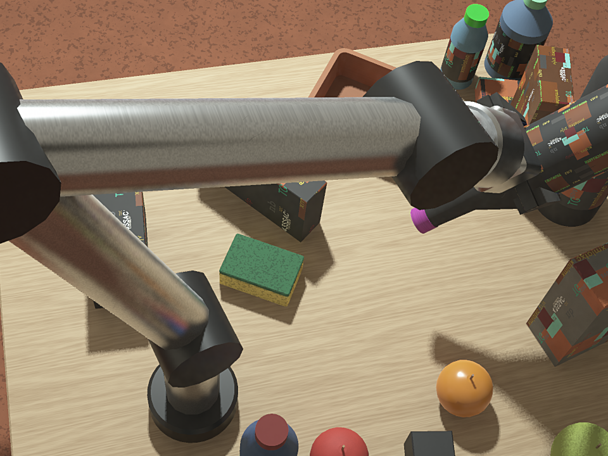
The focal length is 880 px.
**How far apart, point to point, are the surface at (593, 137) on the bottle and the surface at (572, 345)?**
They're about 26cm apart.

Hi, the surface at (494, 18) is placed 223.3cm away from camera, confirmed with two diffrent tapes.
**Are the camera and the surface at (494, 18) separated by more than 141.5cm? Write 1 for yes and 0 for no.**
1

